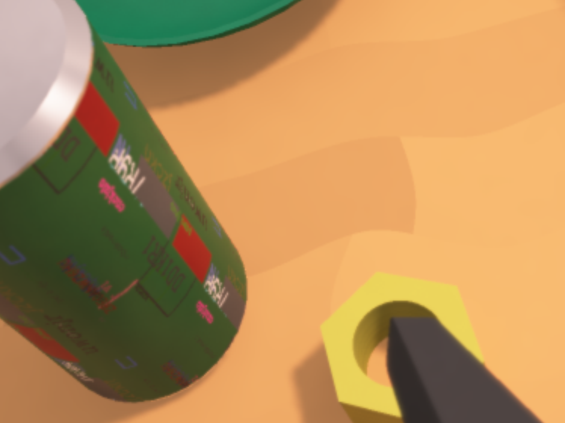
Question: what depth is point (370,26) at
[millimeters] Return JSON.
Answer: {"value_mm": 328}

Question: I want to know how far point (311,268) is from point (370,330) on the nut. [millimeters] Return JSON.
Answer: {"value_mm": 35}

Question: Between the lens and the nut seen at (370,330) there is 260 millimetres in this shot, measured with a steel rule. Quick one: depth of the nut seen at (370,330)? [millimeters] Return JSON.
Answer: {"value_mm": 260}

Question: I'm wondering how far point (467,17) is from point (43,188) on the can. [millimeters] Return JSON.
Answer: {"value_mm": 192}

